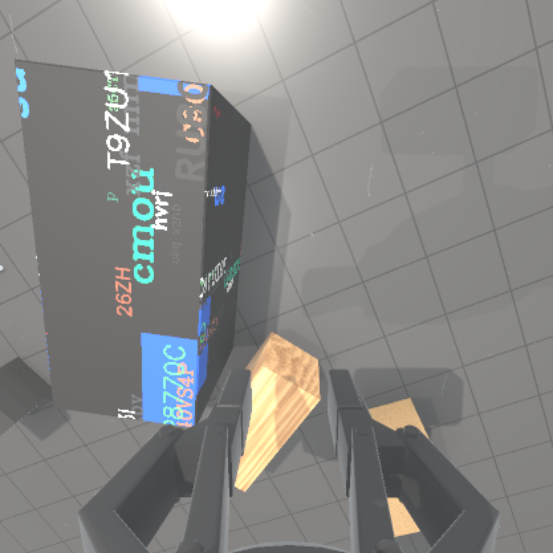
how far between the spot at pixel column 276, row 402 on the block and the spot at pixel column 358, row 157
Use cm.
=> 16 cm
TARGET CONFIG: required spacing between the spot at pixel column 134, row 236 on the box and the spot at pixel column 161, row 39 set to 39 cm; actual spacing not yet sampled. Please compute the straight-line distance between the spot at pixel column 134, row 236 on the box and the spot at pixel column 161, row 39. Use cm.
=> 14 cm
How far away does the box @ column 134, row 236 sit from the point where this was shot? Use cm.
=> 15 cm
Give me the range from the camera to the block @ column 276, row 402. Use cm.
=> 21 cm
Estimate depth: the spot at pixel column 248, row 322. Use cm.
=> 25 cm
